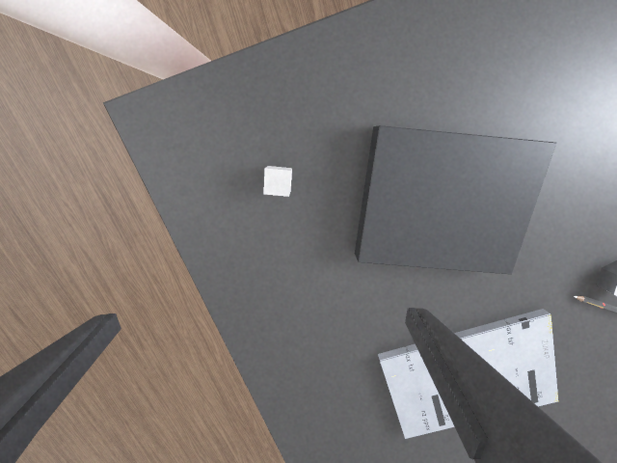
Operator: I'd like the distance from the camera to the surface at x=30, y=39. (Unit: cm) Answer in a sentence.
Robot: The depth of the surface at x=30, y=39 is 85.6 centimeters.
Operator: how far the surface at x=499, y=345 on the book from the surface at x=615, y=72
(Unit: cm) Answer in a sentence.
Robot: As the crow flies, the surface at x=499, y=345 on the book to the surface at x=615, y=72 is 29.7 centimeters.
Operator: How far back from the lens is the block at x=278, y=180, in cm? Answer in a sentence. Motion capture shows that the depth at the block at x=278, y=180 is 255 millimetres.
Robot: The camera is separated from the block at x=278, y=180 by 25.5 centimeters.
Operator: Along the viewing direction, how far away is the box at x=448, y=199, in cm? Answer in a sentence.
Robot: The camera sees the box at x=448, y=199 at a depth of 26 centimeters.
